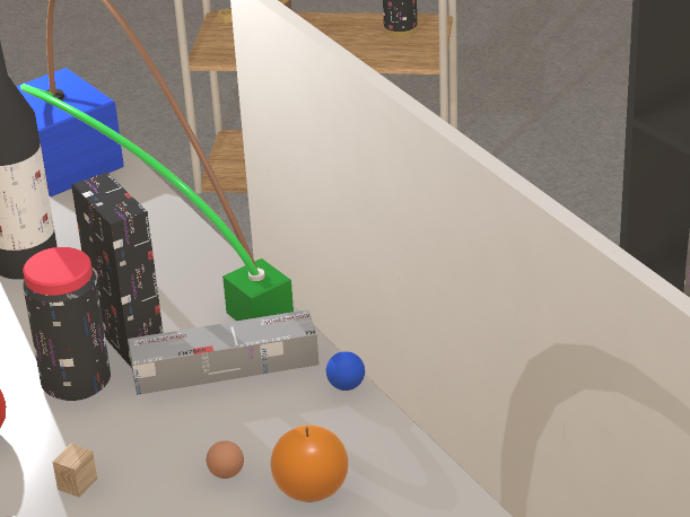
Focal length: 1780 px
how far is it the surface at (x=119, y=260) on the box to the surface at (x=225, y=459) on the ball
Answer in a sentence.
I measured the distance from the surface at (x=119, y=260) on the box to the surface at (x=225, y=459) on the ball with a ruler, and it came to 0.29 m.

Between the surface at (x=119, y=260) on the box and the surface at (x=225, y=459) on the ball, the distance is 0.29 m.

